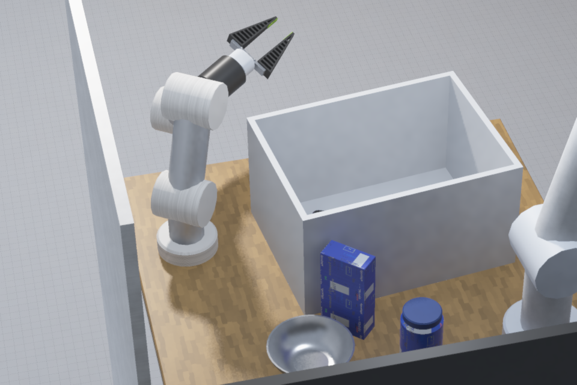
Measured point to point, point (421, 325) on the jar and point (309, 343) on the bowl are 0.2 m apart.
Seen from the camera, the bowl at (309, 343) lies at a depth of 2.9 m.
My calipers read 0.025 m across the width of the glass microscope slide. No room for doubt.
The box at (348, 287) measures 0.1 m across.
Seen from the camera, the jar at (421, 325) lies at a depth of 2.8 m.
